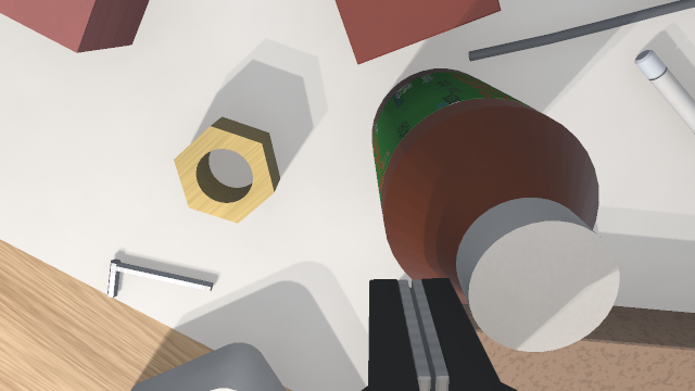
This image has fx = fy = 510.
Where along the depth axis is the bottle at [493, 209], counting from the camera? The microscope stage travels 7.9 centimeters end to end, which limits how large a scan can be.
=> roughly 10.9 centimeters
